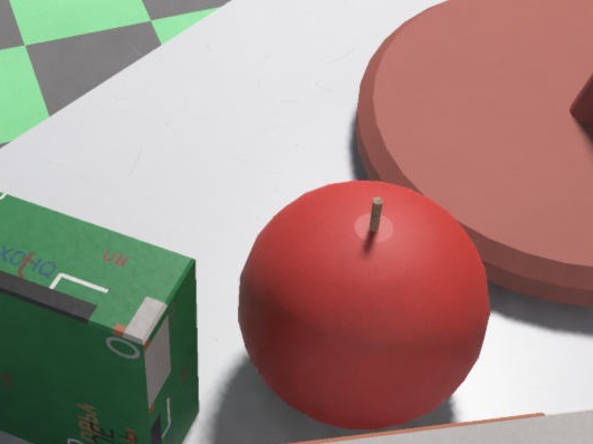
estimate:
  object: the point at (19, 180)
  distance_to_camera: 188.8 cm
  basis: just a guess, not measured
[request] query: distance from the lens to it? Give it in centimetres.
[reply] 39.8
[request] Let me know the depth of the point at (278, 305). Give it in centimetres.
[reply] 30.5
